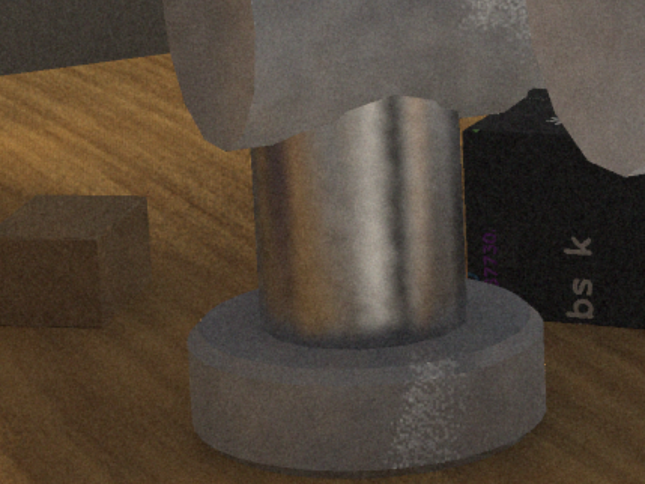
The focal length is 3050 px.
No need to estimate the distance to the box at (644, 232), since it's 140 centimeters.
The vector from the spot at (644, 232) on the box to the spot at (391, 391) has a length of 22.3 centimeters.
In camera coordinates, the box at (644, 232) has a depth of 140 centimeters.
